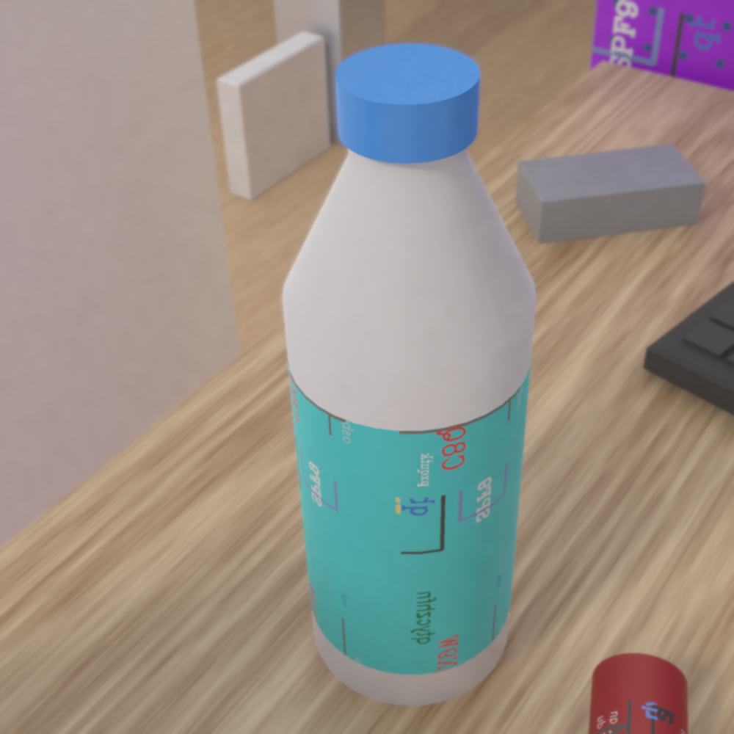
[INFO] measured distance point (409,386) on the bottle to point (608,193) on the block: 285 mm.
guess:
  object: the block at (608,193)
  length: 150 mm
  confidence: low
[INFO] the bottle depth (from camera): 242 mm.
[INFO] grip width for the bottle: 58 mm.
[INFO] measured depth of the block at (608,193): 495 mm.
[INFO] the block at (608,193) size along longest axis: 86 mm.
